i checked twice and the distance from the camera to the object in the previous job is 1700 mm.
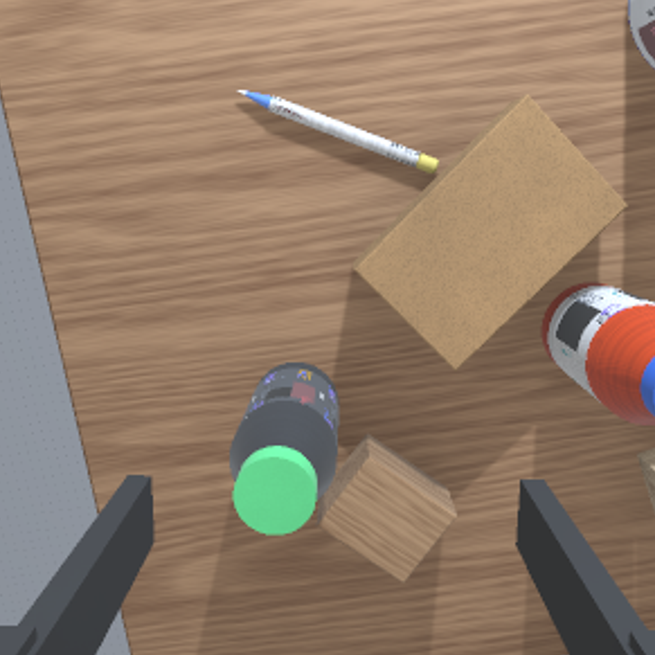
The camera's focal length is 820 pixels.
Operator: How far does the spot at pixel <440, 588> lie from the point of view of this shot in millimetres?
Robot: 439 mm.
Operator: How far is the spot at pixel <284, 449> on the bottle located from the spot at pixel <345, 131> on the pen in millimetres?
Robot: 166 mm.
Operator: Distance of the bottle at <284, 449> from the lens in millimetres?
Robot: 302 mm.
